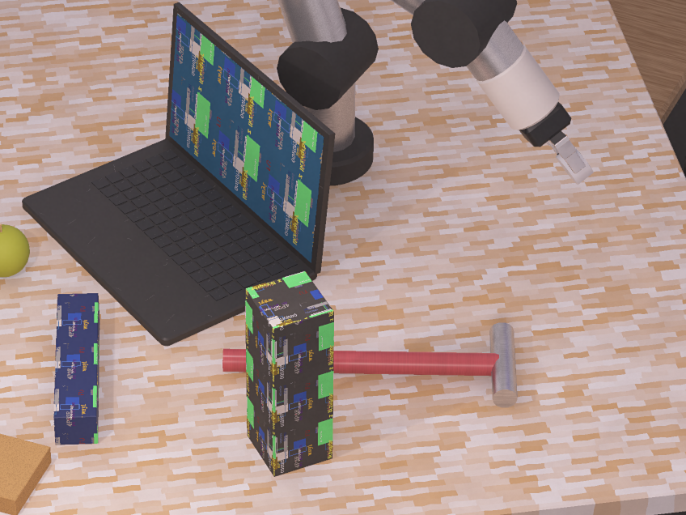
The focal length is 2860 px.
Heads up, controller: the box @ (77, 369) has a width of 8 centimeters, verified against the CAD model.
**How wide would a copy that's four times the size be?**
32 centimeters

